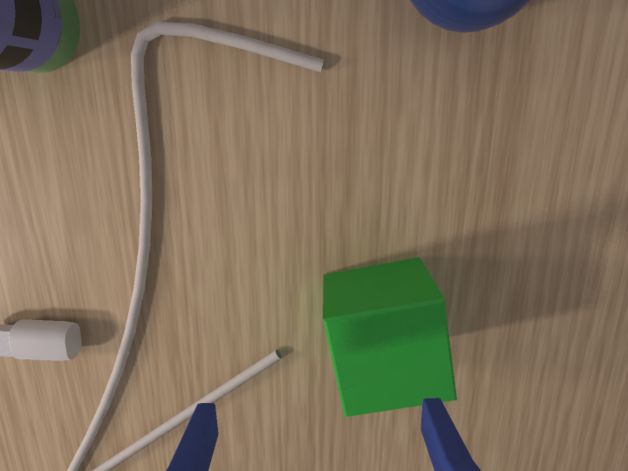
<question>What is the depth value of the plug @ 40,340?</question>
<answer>23.7 cm</answer>
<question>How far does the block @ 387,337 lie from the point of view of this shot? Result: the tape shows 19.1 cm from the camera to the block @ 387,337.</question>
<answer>19.1 cm</answer>
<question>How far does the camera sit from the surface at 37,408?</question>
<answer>27.1 cm</answer>
